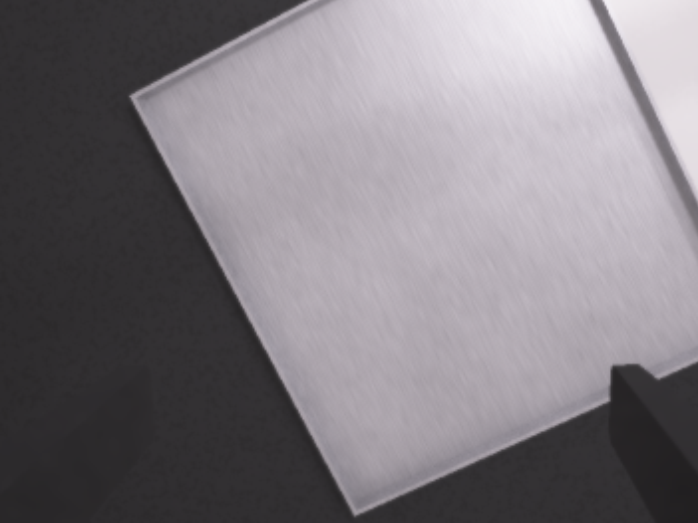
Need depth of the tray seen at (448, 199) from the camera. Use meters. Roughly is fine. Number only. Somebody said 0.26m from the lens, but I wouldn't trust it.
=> 0.36
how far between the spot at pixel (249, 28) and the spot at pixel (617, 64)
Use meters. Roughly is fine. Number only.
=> 0.24
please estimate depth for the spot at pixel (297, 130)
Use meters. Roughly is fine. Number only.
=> 0.37
